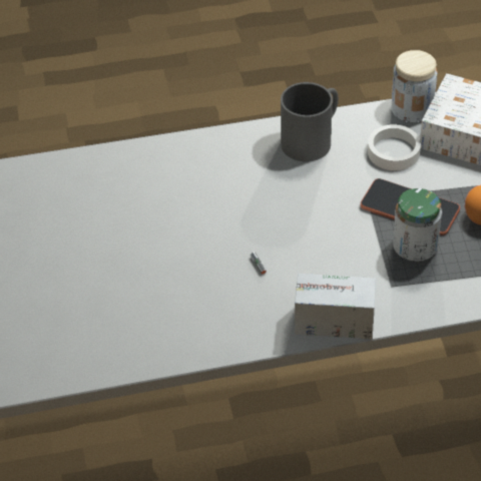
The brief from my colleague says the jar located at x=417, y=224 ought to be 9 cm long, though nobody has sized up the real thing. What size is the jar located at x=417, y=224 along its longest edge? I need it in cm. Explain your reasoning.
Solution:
Depth ≈ 244.5 cm
Opposite edges: (414, 260), (420, 188)
Size in pixels = √((420 - 414)² + (260 - 188)²) = 72 px
Focal length ≈ 1490 px
Physical size = depth · size in pixels / focal length = 244.5 · 72 / 1490 = 11.8 cm
